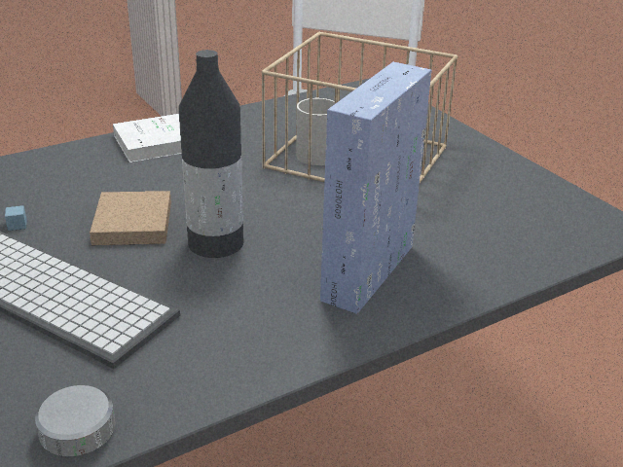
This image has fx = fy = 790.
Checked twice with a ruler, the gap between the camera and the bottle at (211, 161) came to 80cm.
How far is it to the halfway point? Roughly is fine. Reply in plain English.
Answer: That would be 40cm.
